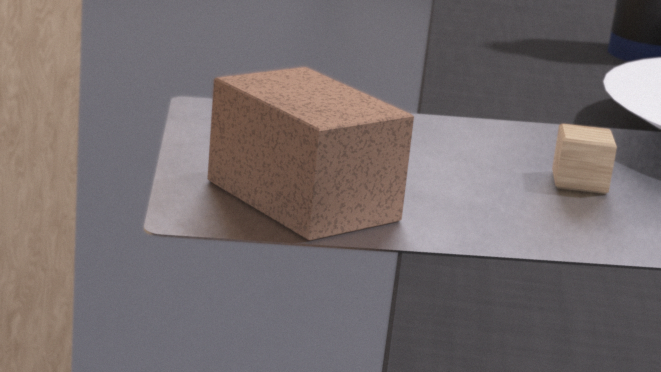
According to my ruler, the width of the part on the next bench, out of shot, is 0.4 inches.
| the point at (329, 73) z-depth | 136.3 inches |
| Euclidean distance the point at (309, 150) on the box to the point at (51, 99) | 23.8 inches |
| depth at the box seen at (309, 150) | 22.7 inches |
